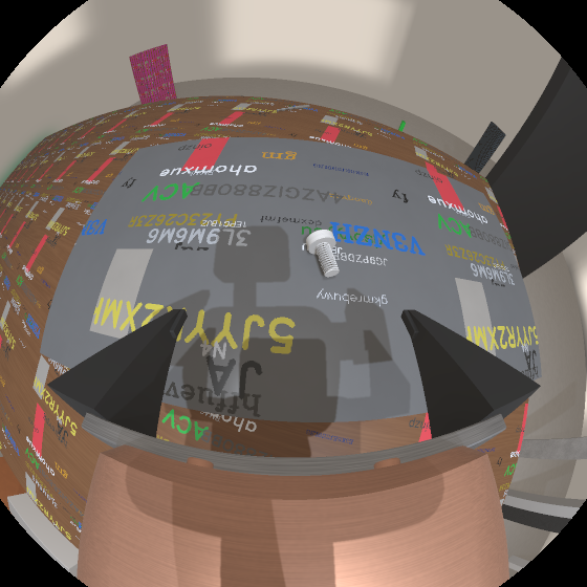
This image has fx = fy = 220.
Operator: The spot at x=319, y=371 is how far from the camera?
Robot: 5.7 inches
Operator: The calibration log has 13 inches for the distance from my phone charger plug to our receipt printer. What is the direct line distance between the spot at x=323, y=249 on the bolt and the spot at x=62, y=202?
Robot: 16.6 inches
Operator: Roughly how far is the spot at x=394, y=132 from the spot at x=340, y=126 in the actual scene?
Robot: 4.7 inches
